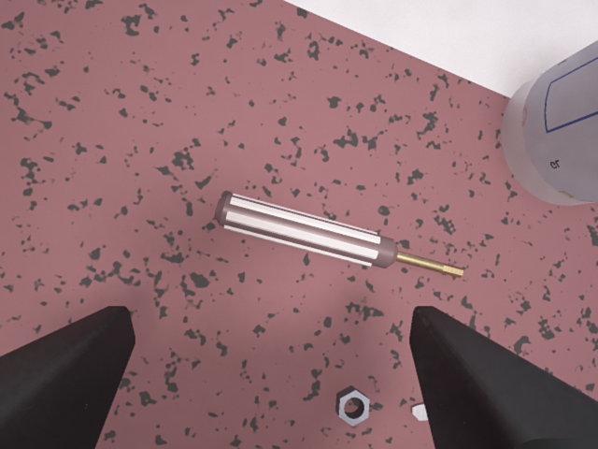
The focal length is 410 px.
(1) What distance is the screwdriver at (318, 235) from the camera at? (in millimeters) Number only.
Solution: 167
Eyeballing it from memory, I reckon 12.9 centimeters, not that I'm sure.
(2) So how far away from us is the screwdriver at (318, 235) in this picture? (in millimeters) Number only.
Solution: 167
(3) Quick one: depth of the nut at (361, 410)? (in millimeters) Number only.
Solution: 175
